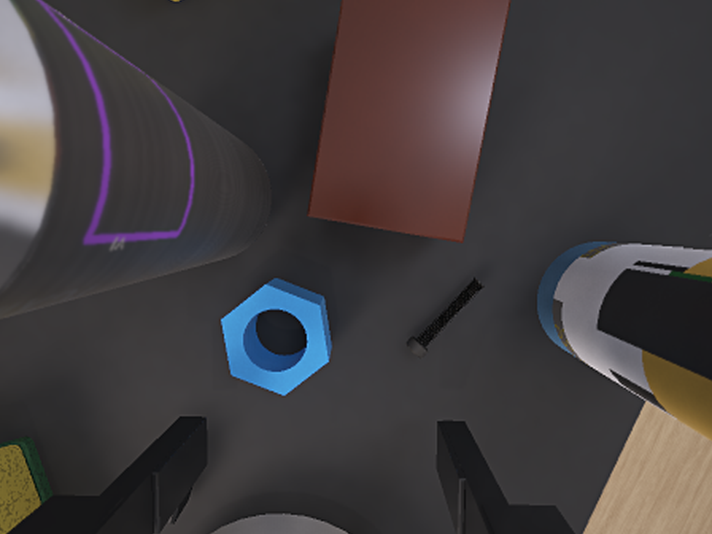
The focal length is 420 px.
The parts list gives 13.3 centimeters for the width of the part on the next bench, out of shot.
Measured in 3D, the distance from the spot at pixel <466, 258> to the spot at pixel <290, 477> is 12.5 centimeters.
